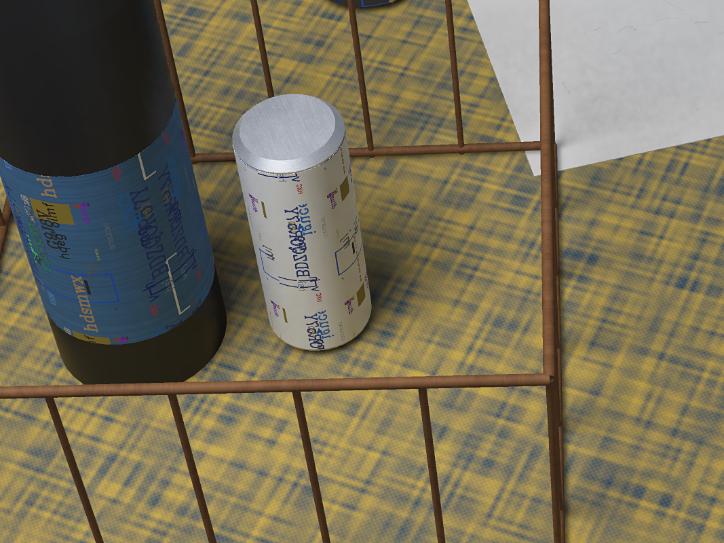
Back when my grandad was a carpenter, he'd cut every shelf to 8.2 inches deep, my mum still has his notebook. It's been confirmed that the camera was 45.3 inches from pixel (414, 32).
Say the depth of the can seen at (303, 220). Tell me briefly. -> 36.1 inches from the camera.
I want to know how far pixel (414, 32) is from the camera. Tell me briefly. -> Depth: 45.3 inches.
